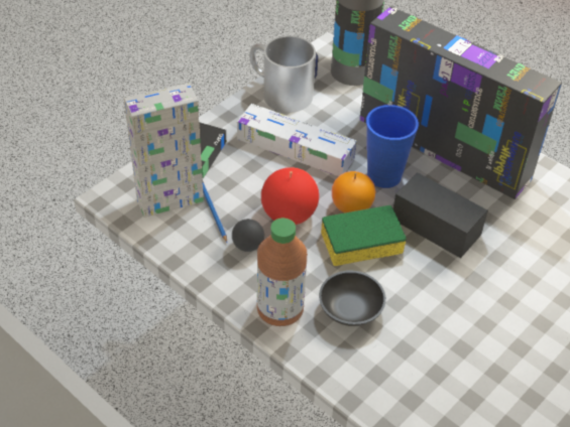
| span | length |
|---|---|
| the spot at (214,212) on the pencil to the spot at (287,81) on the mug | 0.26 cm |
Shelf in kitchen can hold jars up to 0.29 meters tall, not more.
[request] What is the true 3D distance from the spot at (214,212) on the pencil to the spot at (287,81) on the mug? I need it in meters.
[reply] 0.26 cm can't be right. It looks like about 0.26 meters.
